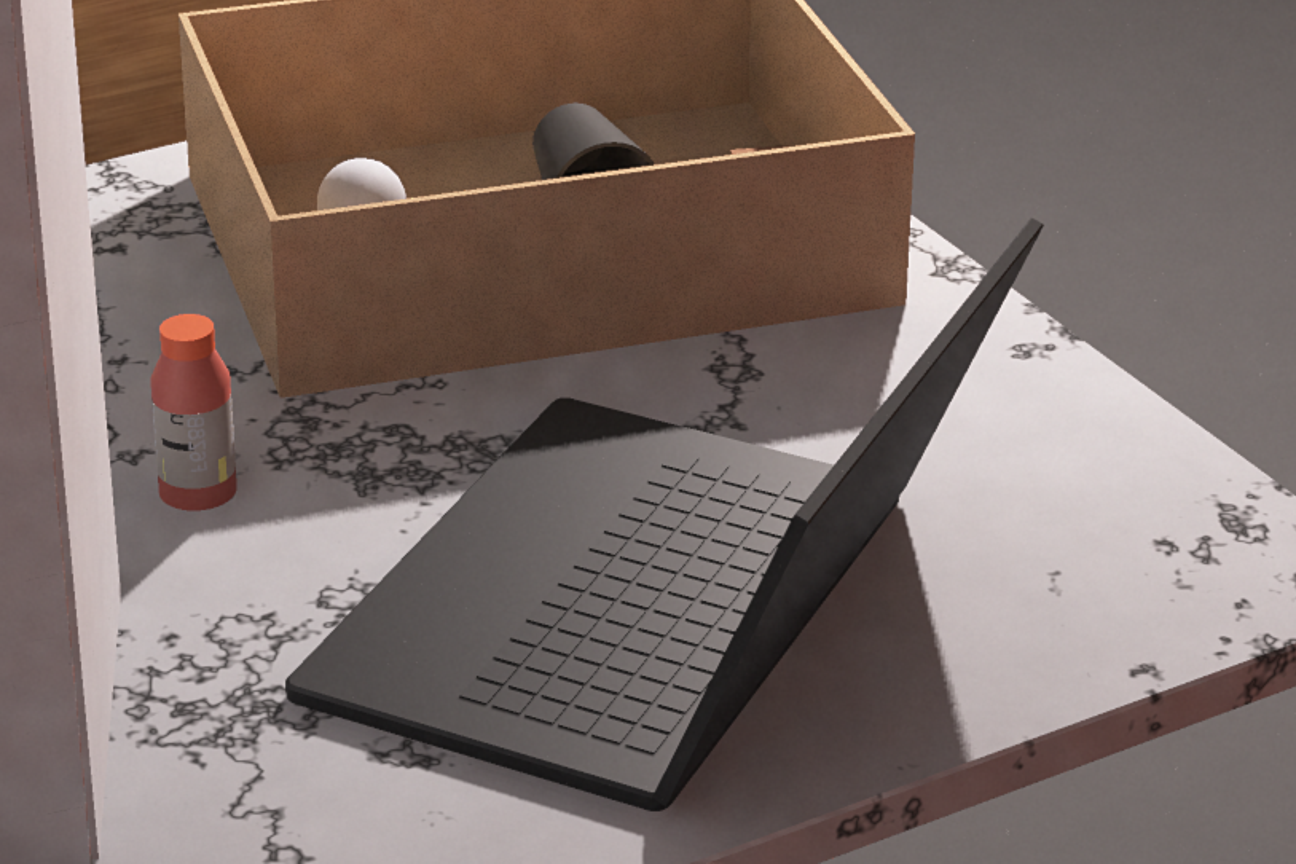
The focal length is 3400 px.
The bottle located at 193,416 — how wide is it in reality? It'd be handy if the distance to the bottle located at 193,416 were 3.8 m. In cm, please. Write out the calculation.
Distance: about 190.2 cm
Edge pixels: (154, 414), (232, 409)
Apparent size = sqrt((232 - 154)^2 + (414 - 409)^2) = 78 px
Actual size = distance * apparent size / focal length = 190.2 * 78 / 3400 = 4.4 cm
